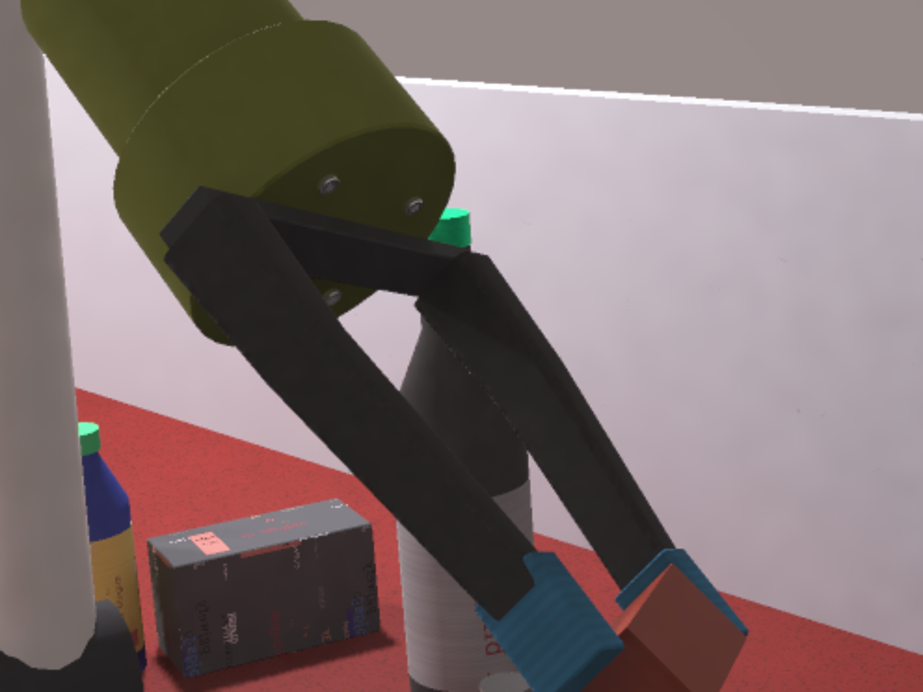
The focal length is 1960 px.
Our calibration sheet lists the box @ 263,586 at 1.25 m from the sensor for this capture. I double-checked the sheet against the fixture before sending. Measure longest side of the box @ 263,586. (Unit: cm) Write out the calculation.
Distance = 125.0 cm (your figure)
Edges: (155, 610), (375, 563)
Apparent size = √((375 − 155)² + (610 − 563)²) = 225 px
Real size = distance × apparent size / focal length = 125.0 × 225 / 1960 = 14.3 cm
